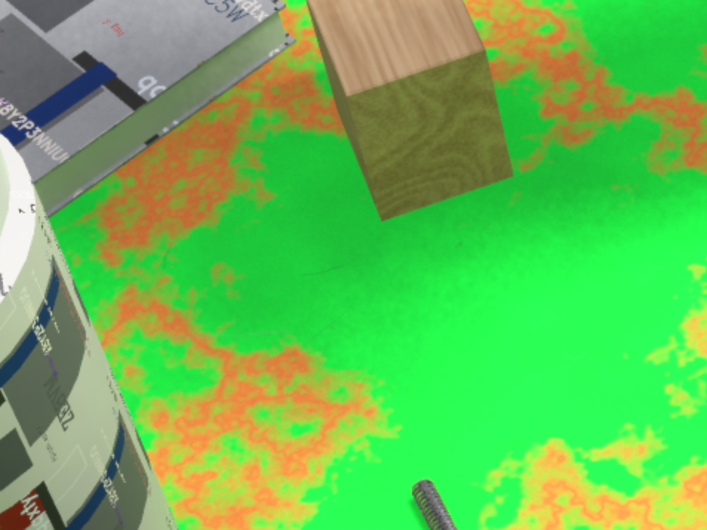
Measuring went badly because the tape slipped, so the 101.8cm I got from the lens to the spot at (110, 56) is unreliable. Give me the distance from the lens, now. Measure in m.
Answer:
about 0.761 metres
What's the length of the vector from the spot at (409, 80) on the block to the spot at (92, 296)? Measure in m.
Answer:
about 0.105 metres
